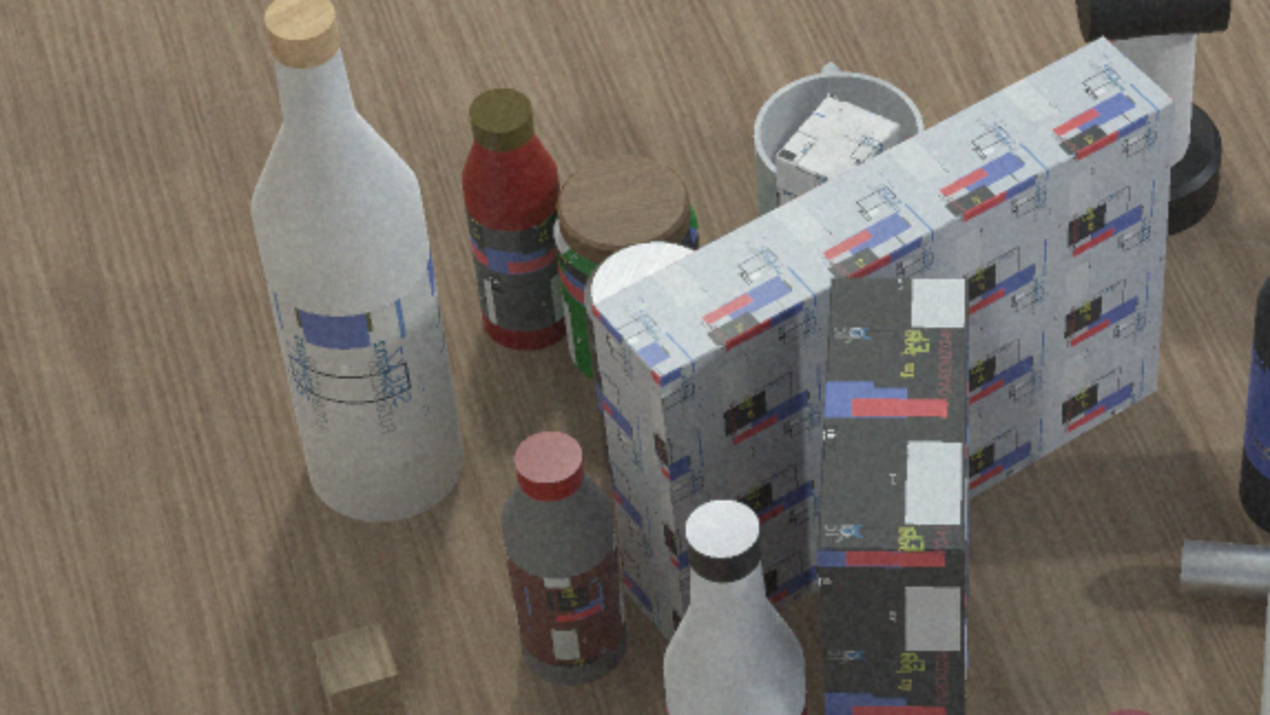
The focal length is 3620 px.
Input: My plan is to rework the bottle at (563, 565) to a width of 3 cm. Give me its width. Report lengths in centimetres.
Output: 5 cm
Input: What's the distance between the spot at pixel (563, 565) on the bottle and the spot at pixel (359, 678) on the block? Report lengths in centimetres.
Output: 12 cm
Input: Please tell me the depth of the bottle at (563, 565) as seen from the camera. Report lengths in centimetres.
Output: 164 cm
